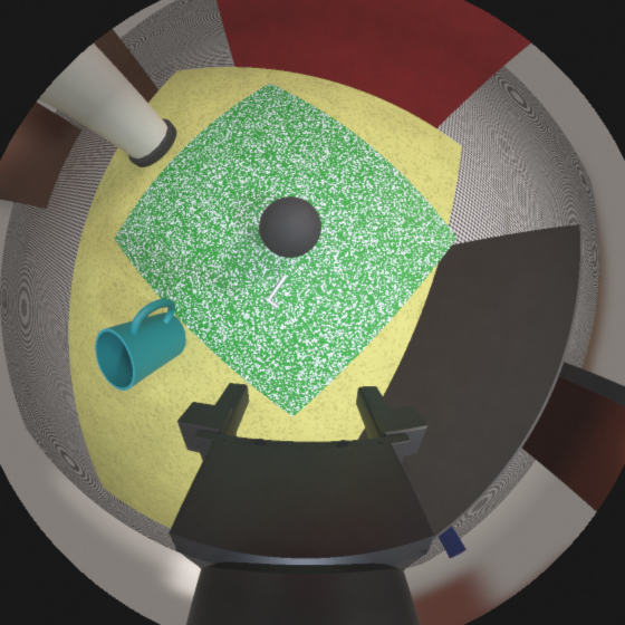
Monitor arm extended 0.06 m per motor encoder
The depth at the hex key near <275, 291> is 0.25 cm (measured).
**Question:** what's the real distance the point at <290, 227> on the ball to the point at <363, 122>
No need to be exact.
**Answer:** 0.23 m.

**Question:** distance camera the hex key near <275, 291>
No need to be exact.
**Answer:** I think there's been a mix-up: it looks like 0.25 m, not 0.25 cm.

